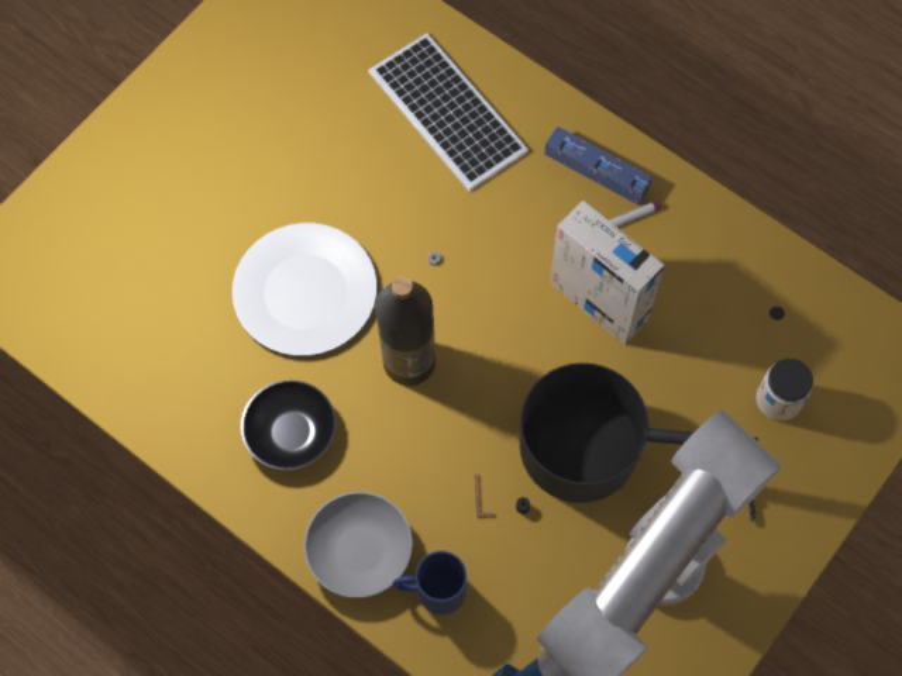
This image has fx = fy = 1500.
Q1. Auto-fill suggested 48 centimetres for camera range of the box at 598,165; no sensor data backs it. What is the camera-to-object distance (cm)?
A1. approx. 258 centimetres

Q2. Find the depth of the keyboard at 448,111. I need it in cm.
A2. approx. 265 centimetres

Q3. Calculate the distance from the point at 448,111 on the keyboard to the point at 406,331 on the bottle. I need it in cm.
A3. approx. 56 centimetres

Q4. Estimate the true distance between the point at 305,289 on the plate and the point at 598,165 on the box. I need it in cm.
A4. approx. 55 centimetres

